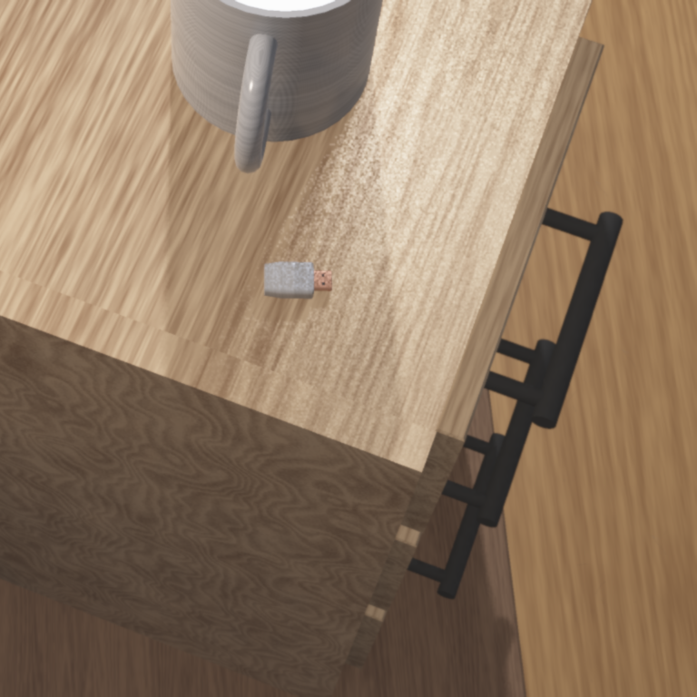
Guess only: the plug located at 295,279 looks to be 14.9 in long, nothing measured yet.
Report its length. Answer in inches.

Around 1 in.

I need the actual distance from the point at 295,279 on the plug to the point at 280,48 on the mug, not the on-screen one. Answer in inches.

Around 3.4 in.

